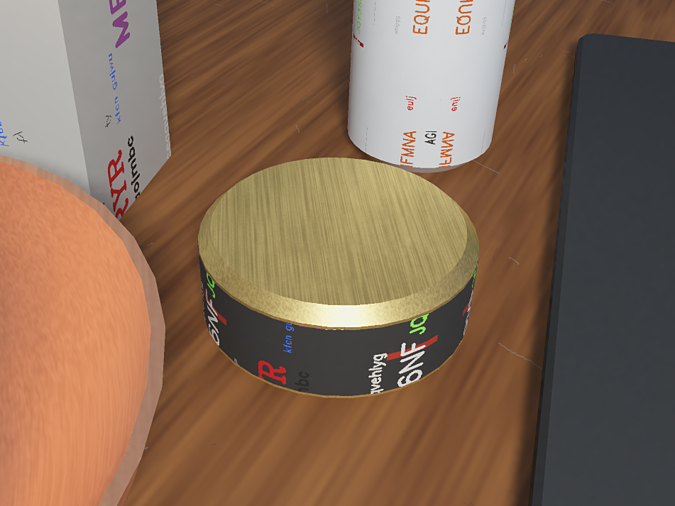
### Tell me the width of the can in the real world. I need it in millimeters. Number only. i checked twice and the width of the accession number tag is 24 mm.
79

